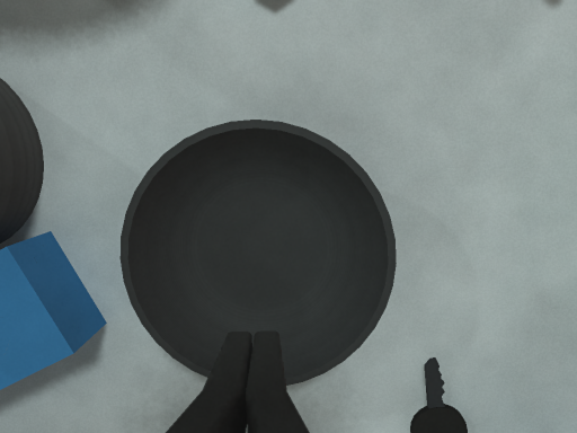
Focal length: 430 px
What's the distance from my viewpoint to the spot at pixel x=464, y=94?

Roughly 17.2 cm

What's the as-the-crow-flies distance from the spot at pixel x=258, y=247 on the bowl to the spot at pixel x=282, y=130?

Roughly 5.3 cm

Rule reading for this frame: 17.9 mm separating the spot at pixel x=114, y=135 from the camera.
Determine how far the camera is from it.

About 17.9 cm, going by the photo. Is 17.9 mm a typo?

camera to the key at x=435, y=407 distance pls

Roughly 19.2 cm

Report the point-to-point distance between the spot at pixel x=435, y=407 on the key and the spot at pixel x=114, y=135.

Roughly 18.3 cm

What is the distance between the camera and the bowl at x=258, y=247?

Roughly 18.1 cm

